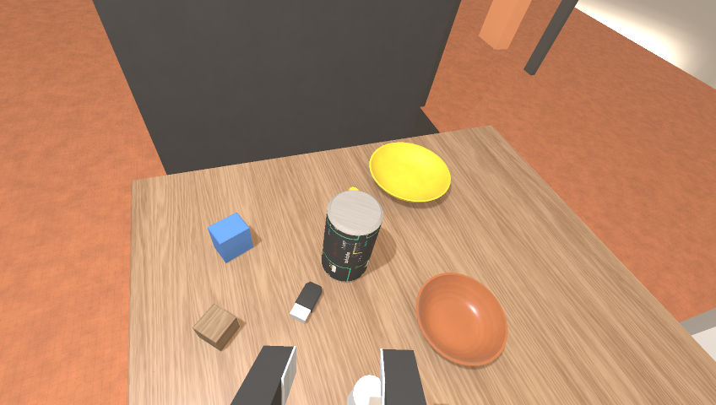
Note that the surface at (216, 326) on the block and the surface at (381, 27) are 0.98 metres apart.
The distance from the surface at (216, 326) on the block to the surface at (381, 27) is 0.98 metres.
